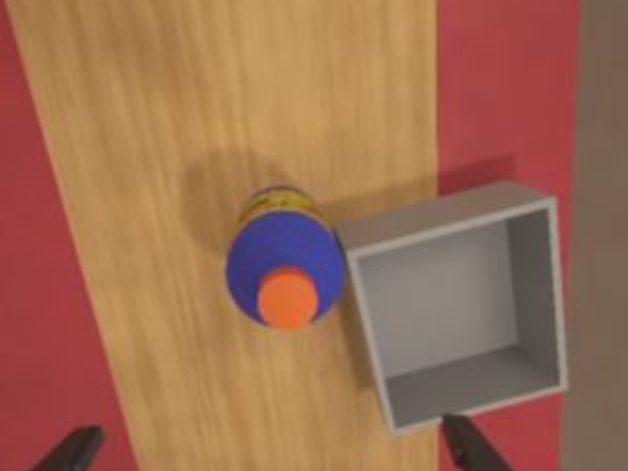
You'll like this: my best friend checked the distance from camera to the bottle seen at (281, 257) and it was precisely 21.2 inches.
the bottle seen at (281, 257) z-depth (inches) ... 21.2
